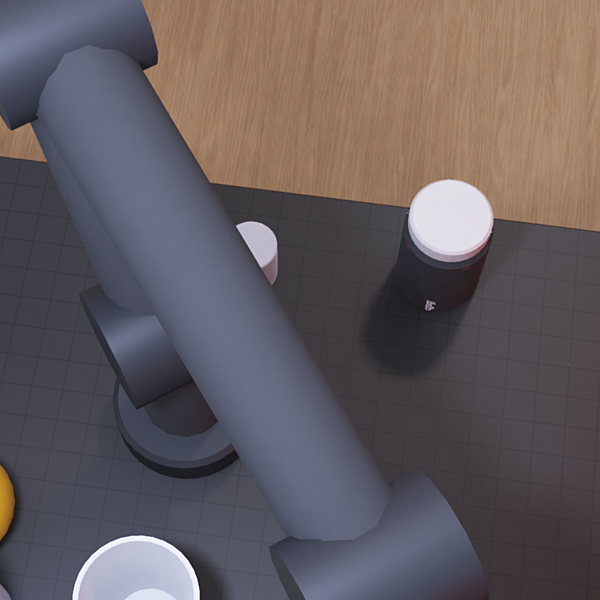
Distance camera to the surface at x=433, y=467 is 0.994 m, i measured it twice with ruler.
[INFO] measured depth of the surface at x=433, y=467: 0.994 m
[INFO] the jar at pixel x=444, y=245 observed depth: 0.948 m
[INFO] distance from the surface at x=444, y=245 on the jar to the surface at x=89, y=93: 0.325 m
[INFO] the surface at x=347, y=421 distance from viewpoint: 0.704 m
